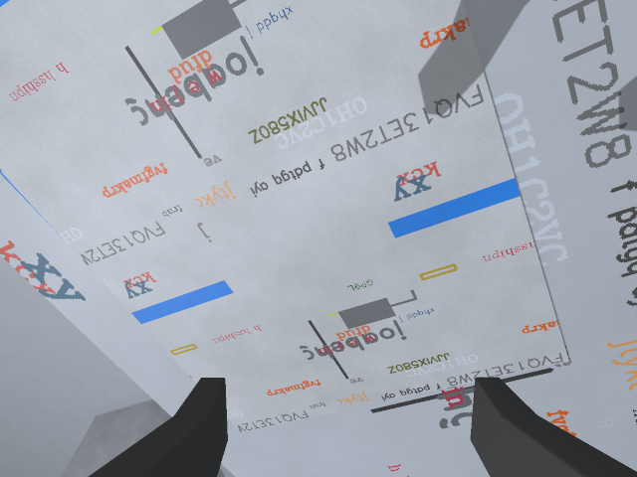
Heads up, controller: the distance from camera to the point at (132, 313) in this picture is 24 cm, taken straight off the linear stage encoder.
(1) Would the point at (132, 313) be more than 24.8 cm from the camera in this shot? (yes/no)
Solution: No.
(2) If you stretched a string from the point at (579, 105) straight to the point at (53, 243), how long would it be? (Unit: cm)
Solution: 23.2 cm.
